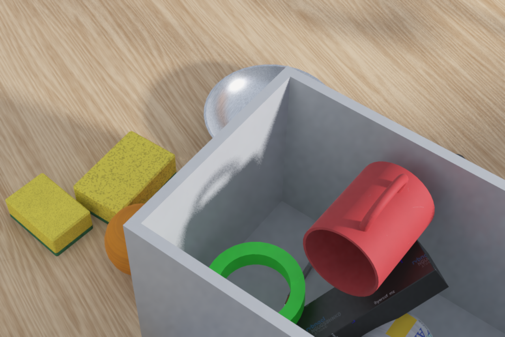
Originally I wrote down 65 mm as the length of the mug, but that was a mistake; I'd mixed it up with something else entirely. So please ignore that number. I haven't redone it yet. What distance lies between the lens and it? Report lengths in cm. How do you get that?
Actual size ≈ 13.5 cm
Opposite edges: (325, 280), (413, 174)
Size in the image = √((413 − 325)² + (280 − 174)²) = 138 px
Focal length ≈ 890 px
Depth = focal length × actual size / size in the image = 890 × 13.5 / 138 = 87.1 cm
